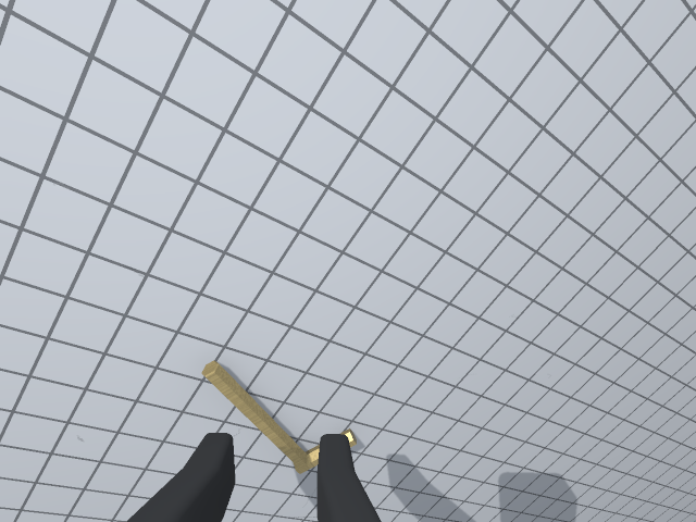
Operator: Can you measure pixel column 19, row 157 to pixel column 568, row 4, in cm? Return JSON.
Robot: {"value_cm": 16.1}
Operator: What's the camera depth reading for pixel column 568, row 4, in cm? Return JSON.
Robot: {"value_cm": 13.6}
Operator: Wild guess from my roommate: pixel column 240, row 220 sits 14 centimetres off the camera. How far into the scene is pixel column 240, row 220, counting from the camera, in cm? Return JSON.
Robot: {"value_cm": 14.6}
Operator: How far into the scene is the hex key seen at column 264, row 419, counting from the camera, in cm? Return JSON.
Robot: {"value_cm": 18.6}
